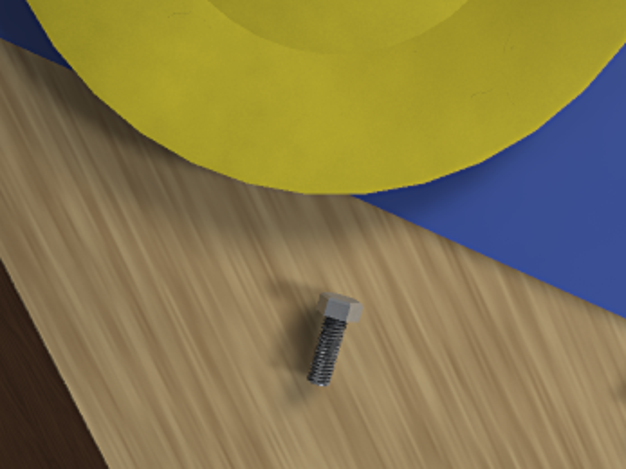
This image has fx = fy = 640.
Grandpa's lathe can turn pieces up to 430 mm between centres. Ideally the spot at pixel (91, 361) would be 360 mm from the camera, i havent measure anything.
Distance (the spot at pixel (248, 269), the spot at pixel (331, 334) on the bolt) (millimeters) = 45
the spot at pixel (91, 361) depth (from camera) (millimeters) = 281
